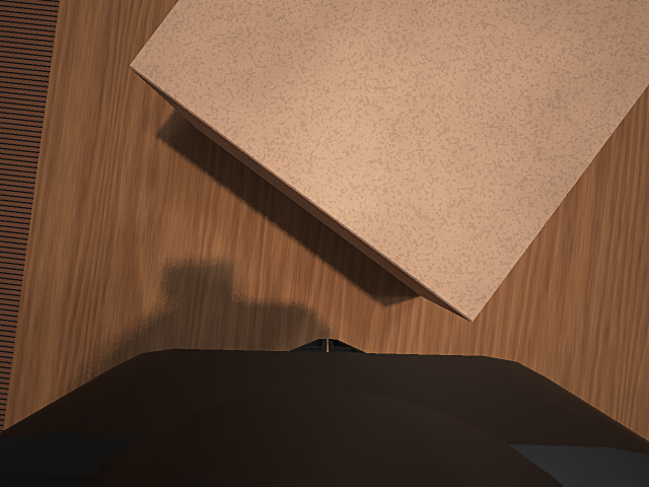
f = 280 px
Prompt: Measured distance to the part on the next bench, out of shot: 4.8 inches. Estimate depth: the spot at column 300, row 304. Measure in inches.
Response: 7.8 inches.

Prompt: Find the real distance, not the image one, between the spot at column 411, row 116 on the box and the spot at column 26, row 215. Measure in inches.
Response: 61.4 inches.

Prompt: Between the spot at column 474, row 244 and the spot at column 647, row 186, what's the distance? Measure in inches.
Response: 7.1 inches.

